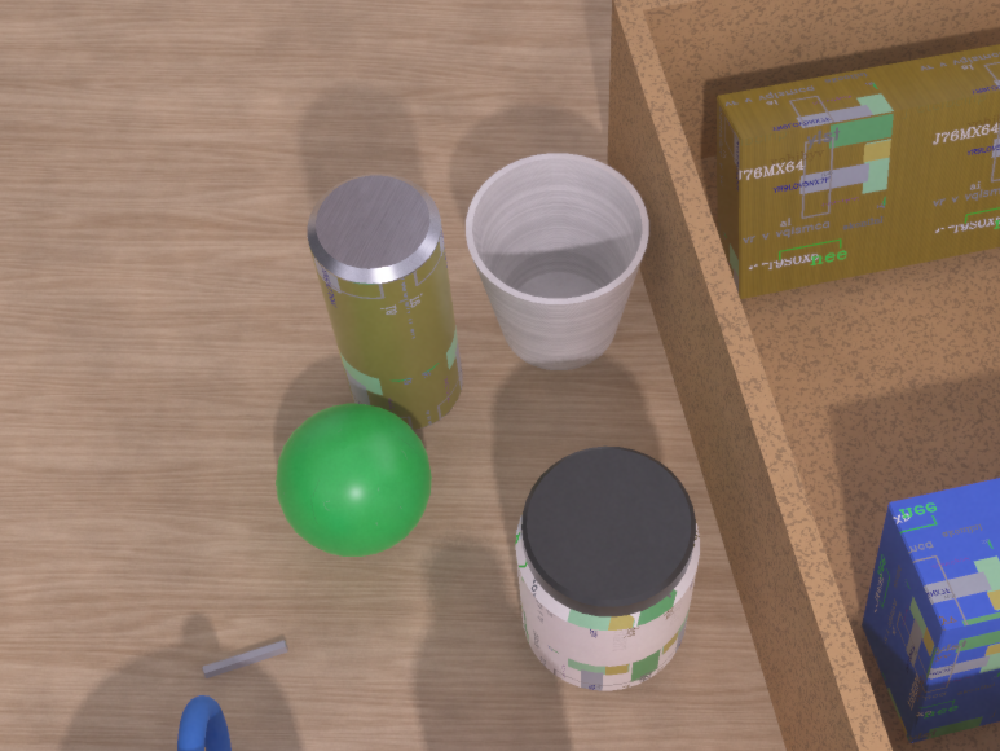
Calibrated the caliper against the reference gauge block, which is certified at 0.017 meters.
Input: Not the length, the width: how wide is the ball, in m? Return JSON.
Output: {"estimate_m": 0.065}
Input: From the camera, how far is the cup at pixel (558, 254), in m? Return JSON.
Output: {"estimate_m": 0.717}
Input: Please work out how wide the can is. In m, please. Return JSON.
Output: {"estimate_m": 0.05}
